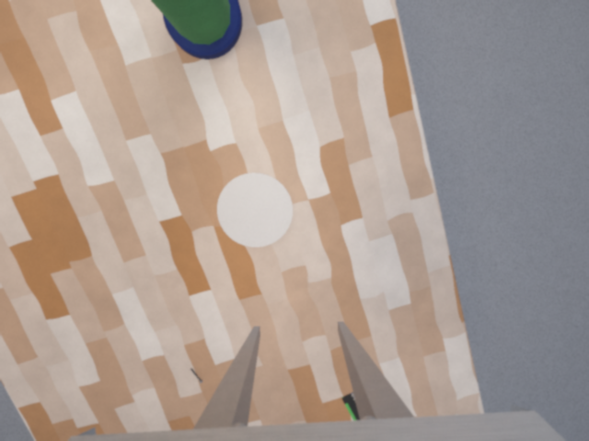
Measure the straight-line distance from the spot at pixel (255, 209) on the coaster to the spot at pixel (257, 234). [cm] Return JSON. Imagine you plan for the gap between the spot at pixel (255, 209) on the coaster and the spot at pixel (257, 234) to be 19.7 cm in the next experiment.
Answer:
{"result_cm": 3.4}
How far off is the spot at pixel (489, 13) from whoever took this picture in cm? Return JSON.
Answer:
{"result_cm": 118.8}
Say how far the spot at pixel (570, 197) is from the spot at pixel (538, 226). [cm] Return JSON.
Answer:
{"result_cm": 16.6}
